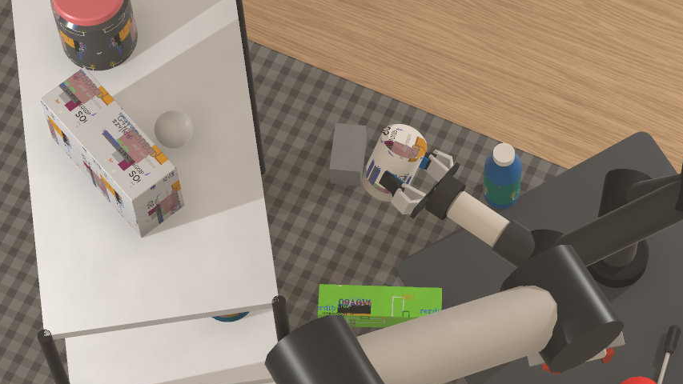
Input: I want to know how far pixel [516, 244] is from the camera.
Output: Looks like 3.2 m.
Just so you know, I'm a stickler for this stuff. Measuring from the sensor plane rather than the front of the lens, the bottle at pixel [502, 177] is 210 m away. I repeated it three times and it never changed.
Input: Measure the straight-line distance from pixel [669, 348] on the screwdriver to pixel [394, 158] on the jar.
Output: Around 0.47 m.
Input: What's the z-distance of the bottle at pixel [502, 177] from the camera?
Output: 210 m can't be right. It looks like about 3.35 m.
